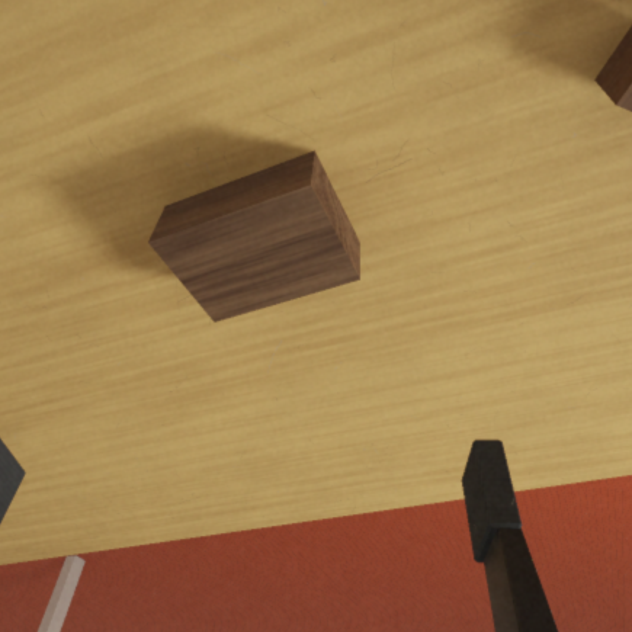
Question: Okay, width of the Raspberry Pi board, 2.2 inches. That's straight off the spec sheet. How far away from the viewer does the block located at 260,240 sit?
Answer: 8.5 inches.

